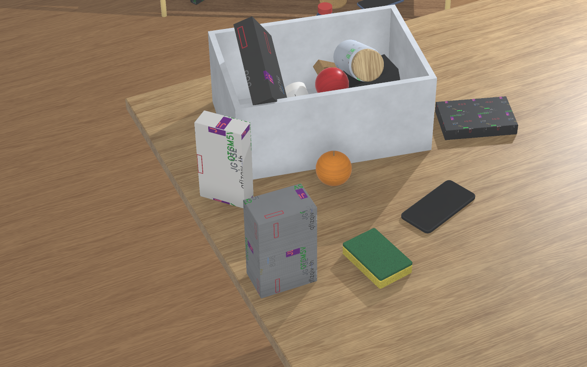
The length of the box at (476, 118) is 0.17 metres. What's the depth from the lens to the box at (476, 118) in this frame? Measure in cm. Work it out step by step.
Physical size: about 17.0 cm (from the question)
Edge pixels: (438, 121), (513, 114)
Size in the image = sqrt((513 - 438)^2 + (121 - 114)^2) = 75 px
Focal length: about 1240 px
Depth = focal length * physical size / size in the image = 1240 * 17.0 / 75 = 281.1 cm
